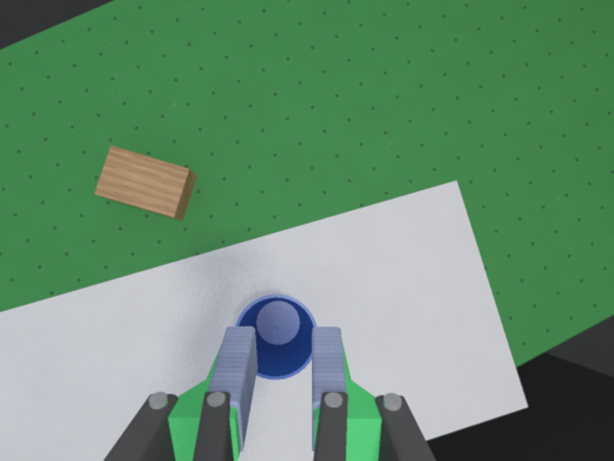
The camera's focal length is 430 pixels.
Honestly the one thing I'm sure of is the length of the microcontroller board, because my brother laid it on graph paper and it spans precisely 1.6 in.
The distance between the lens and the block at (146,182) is 18 in.
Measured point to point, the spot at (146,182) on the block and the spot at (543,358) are 47 in apart.
